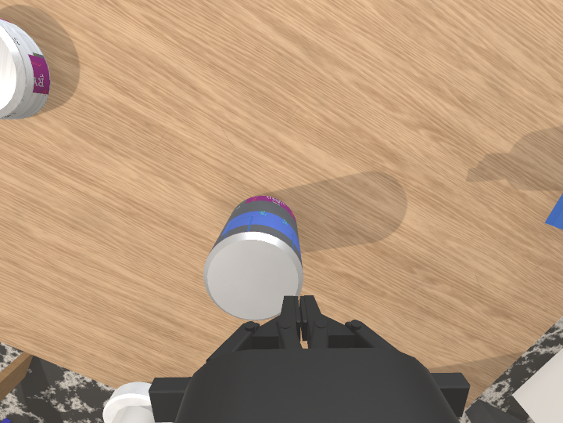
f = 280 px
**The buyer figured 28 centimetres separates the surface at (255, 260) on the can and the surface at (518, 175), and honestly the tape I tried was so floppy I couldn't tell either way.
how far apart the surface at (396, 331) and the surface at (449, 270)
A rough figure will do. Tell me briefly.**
About 10 centimetres.

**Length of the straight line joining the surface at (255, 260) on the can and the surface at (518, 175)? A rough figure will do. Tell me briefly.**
The distance is about 29 centimetres.

